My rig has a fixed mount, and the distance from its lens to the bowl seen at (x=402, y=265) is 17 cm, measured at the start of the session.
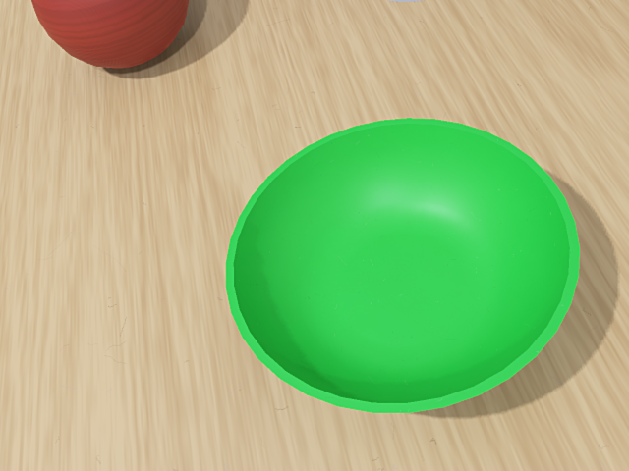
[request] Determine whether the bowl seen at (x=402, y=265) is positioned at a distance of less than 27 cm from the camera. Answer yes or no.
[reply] Yes
